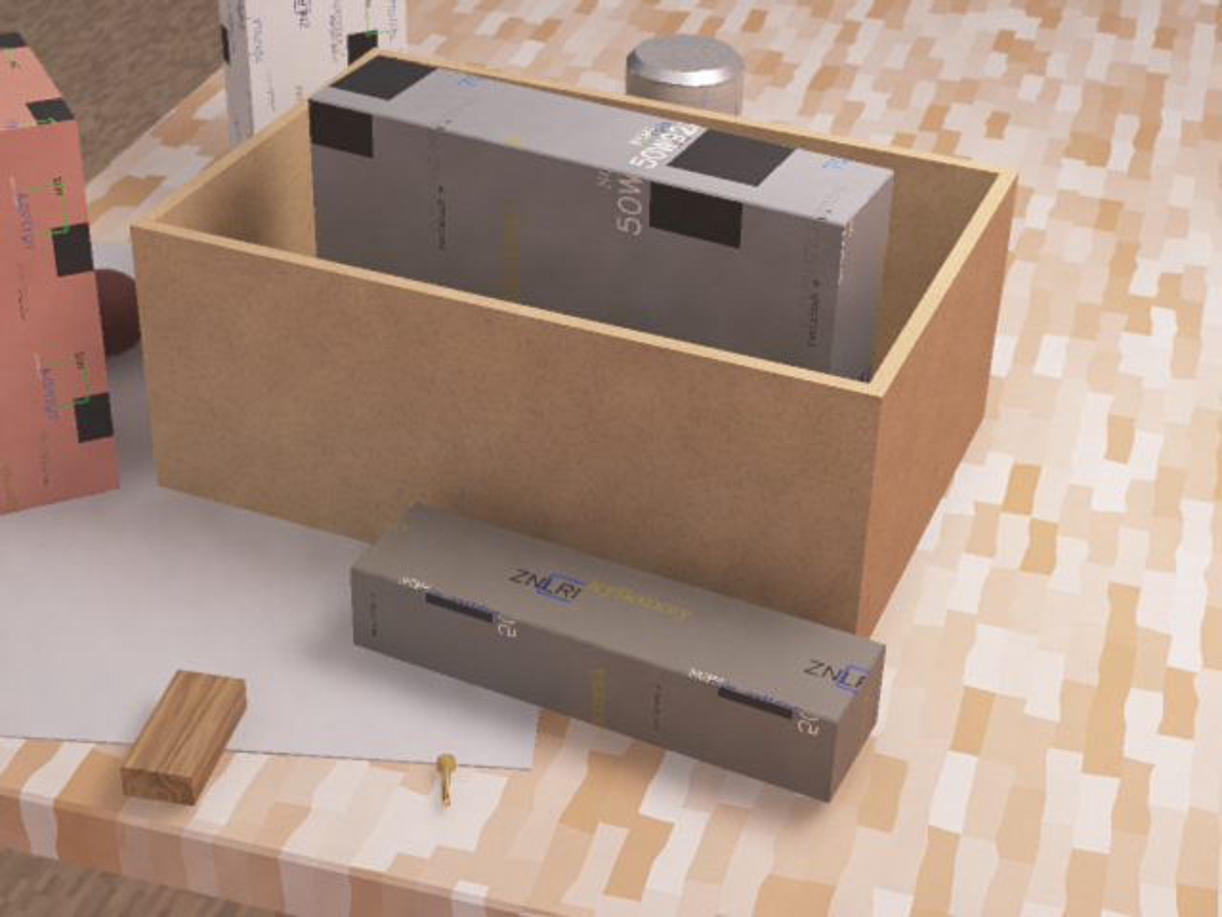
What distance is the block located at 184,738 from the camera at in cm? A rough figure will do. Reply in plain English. 72cm, roughly.
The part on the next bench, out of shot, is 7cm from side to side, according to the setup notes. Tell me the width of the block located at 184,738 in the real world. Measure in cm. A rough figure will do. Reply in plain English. About 3cm.
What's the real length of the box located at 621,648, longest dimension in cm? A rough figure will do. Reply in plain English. 20cm.
